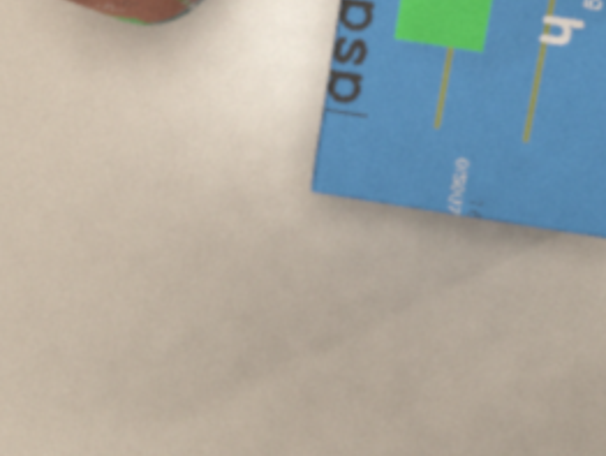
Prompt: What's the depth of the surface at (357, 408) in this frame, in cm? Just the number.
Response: 44.2

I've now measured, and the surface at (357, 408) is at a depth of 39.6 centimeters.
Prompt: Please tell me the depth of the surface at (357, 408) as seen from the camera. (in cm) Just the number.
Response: 39.6

